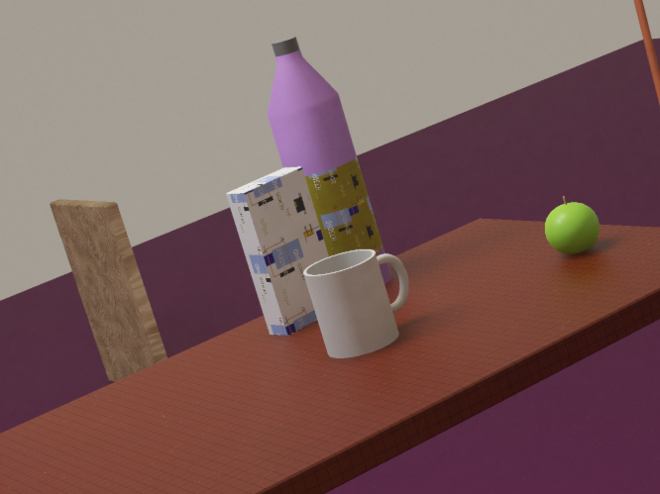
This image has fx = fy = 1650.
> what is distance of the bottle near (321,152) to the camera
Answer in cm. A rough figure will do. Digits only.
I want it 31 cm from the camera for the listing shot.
192
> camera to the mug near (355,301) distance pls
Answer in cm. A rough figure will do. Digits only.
171
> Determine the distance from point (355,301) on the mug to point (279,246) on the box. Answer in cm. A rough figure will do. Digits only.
19
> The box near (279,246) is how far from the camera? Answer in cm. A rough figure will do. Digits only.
187
